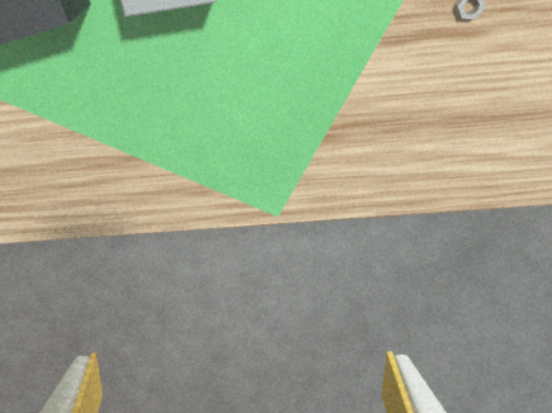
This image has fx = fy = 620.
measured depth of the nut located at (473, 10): 35.5 centimetres
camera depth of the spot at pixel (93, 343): 165.4 centimetres
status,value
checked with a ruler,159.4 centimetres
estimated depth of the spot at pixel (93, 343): 159.4 centimetres
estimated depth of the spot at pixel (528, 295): 157.9 centimetres
